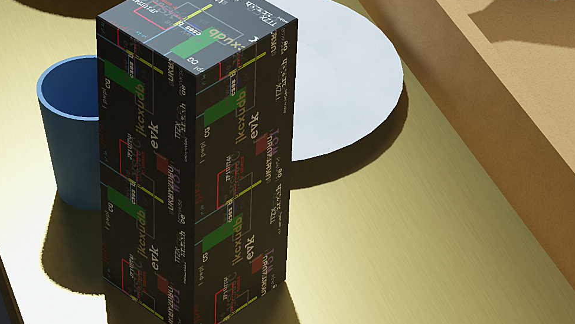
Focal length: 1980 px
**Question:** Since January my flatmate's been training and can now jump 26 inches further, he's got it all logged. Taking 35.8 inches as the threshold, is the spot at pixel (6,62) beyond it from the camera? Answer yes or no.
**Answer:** Yes

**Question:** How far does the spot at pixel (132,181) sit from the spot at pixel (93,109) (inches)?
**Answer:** 5.6 inches

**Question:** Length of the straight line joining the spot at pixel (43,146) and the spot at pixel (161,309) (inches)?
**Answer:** 7.1 inches

